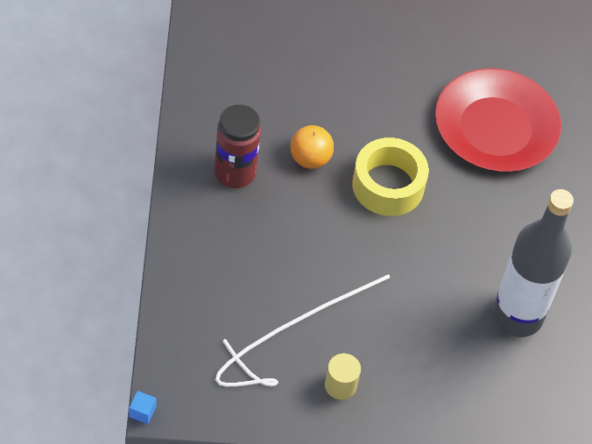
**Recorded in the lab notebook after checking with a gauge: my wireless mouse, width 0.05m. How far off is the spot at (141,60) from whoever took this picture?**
~3.45m.

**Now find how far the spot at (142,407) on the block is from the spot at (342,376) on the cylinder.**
~0.27m.

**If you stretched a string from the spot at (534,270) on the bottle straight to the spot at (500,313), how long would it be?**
~0.15m.

